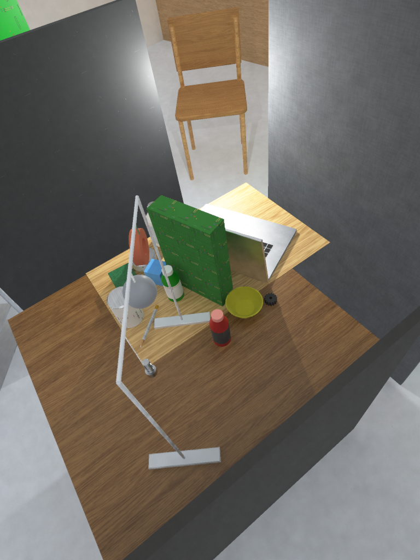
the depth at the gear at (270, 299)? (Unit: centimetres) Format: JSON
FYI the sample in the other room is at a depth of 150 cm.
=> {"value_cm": 99.6}
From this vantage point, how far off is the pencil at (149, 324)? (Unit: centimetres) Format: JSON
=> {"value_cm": 100.3}
